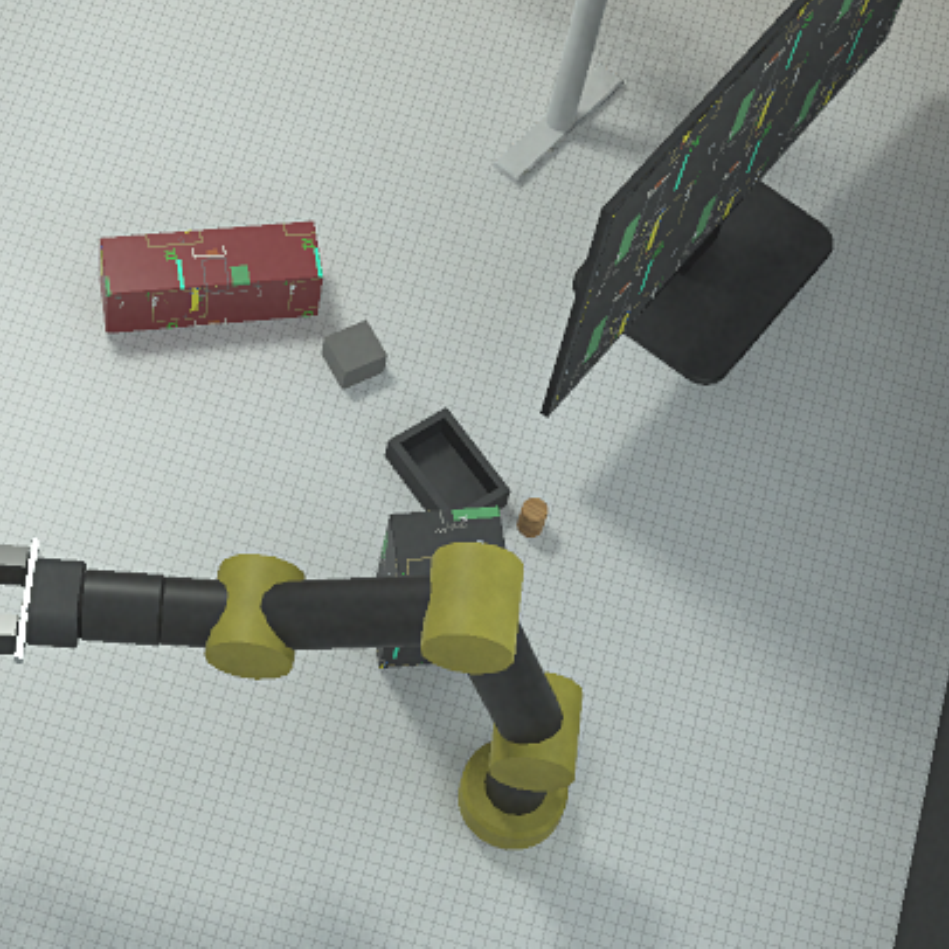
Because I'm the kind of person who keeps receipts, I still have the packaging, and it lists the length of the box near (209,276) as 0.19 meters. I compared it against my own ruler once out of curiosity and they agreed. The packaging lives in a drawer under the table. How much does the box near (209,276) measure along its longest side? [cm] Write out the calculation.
Actual span = 19.0 cm (as stated)
So the length is 19.0 cm.
